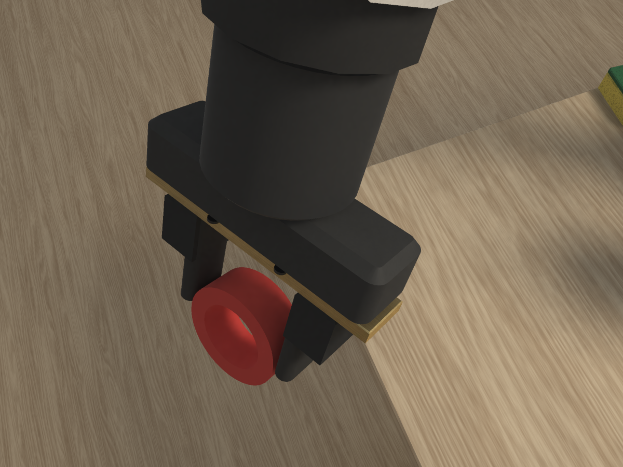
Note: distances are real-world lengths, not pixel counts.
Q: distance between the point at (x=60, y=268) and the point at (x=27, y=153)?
0.395 m

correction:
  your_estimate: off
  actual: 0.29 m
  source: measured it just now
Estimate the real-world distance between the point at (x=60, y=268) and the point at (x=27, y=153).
0.29 m

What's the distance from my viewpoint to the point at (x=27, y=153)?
1.201 m

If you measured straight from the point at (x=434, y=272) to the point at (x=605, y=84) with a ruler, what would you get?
0.23 m

